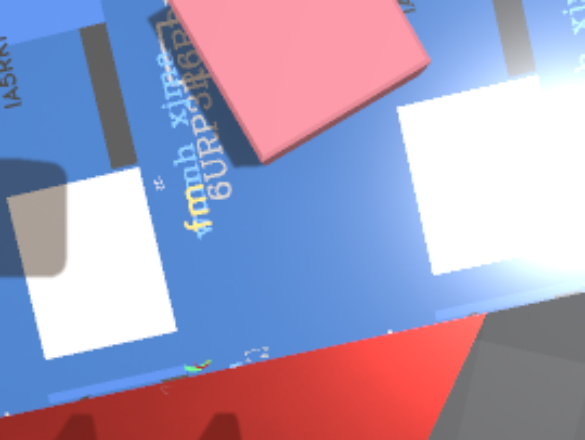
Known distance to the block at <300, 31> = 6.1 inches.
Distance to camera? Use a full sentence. The camera sees the block at <300, 31> at a depth of 6.1 inches.
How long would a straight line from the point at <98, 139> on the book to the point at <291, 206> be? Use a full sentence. The distance from the point at <98, 139> on the book to the point at <291, 206> is 1.6 inches.
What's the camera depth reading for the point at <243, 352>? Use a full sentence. Along the camera's viewing axis, the point at <243, 352> is 6.9 inches out.
